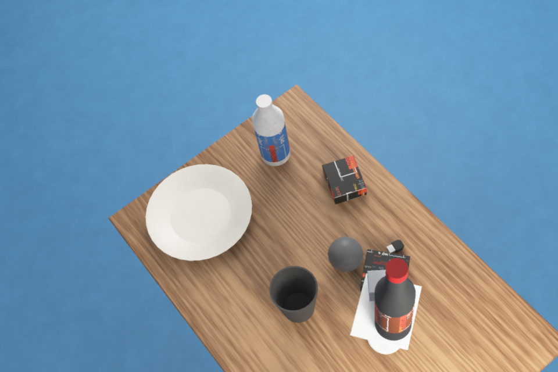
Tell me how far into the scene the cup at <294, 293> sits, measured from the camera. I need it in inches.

Around 53.9 in.

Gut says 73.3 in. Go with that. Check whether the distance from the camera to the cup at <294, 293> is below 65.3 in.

yes

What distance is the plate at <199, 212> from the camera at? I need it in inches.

It's about 58.2 in away.

